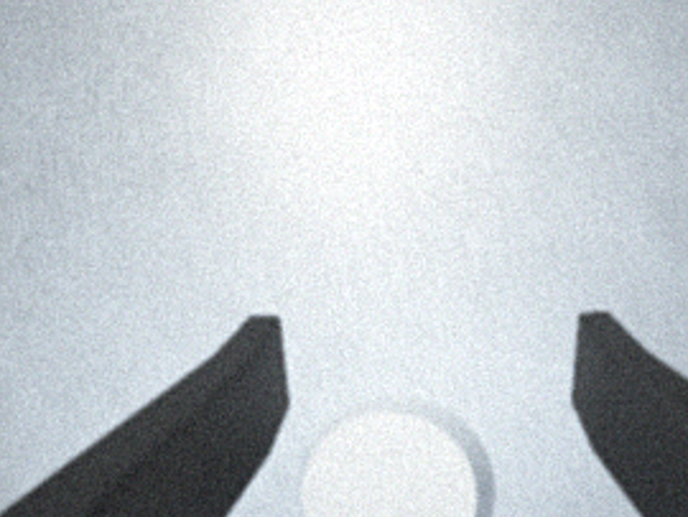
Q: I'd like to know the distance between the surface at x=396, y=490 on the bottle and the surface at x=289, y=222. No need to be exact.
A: around 18 centimeters
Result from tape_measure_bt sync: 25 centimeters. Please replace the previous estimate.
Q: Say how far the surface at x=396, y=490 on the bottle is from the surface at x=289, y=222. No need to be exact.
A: 25 centimeters
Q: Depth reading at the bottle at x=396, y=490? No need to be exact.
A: around 14 centimeters
